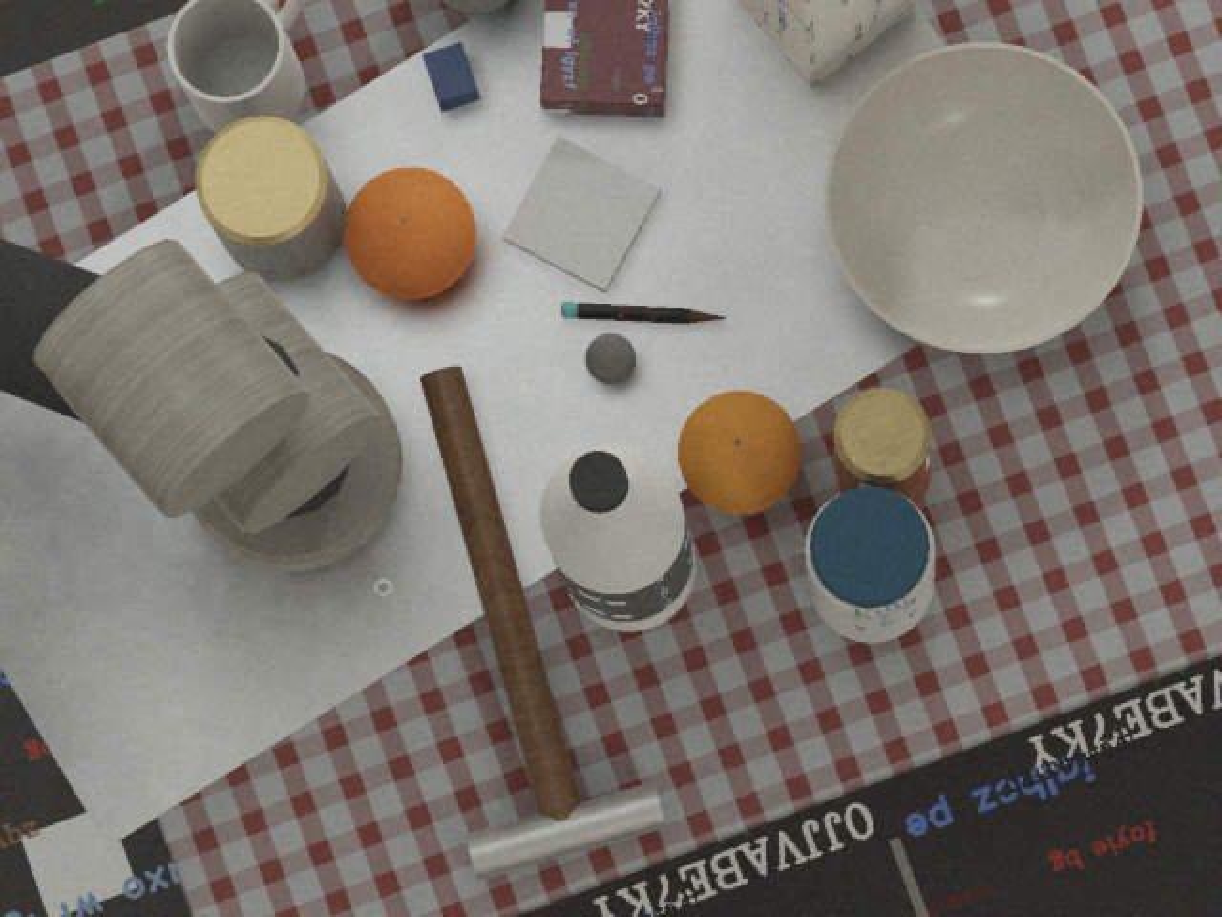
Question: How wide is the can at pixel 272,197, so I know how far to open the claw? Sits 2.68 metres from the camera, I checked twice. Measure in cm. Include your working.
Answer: Distance ≈ 268.0 cm (as stated)
Edges: (213, 228), (329, 170)
Size in pixels = √((329 − 213)² + (228 − 170)²) = 130 px
Focal length ≈ 5230 px
Actual size = distance × size in pixels ÷ focal length = 268.0 × 130 ÷ 5230 = 6.7 cm
